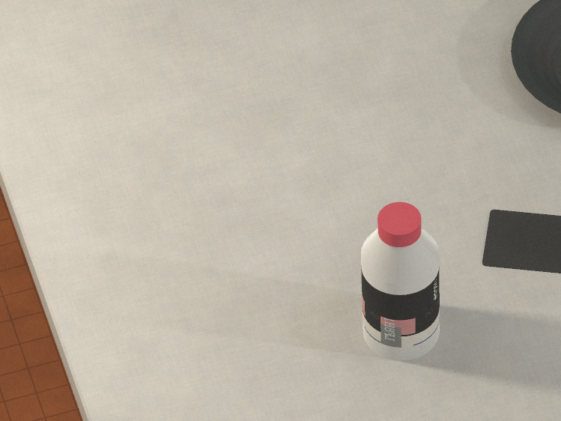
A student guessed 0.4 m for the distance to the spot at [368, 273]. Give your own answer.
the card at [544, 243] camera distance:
2.64 m
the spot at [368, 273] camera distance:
2.52 m
